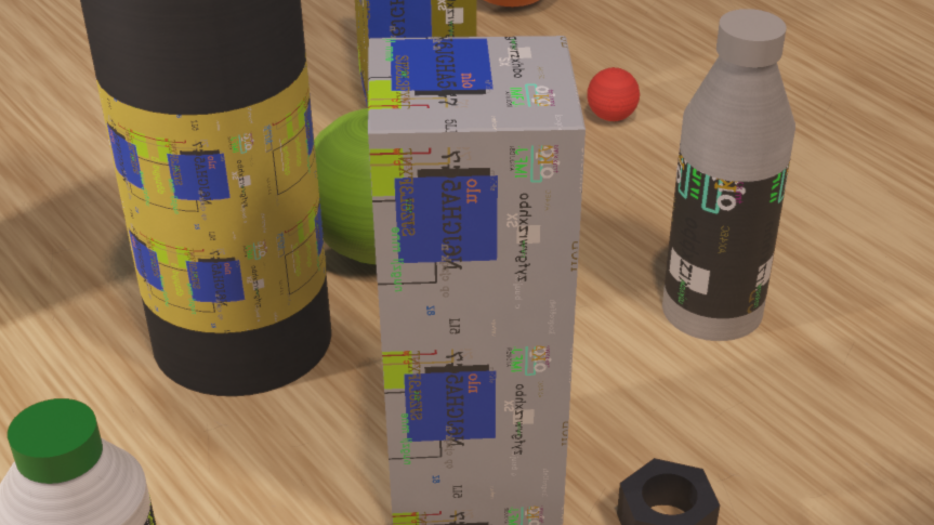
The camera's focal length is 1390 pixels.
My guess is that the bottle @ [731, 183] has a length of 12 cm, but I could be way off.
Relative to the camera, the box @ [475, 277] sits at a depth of 50.8 cm.
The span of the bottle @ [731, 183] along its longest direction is 16.8 cm.
